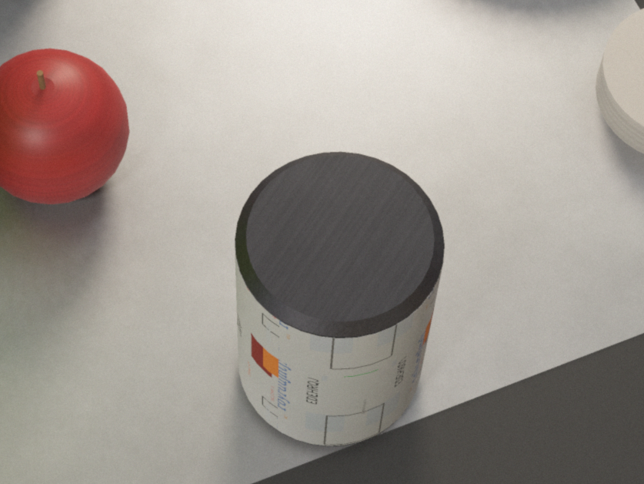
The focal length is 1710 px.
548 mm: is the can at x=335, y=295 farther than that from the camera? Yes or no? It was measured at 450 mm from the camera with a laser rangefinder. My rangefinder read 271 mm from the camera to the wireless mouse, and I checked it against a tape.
no
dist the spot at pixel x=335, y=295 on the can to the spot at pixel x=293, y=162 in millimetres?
43 mm
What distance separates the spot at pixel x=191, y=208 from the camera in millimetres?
558 mm
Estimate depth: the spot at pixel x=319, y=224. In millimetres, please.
460 mm
